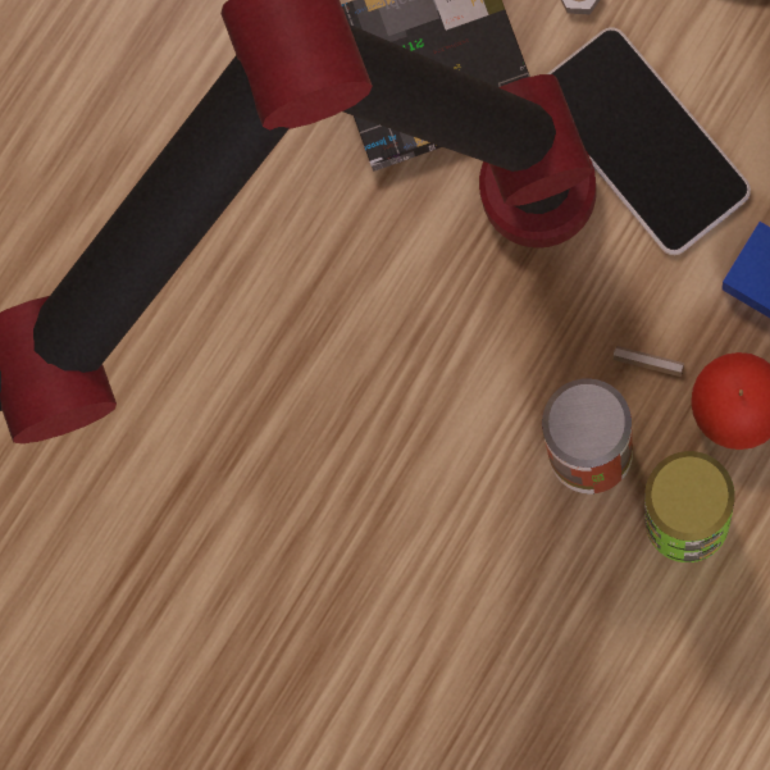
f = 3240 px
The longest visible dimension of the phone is 0.14 m.
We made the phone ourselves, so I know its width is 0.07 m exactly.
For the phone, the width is 0.07 m.
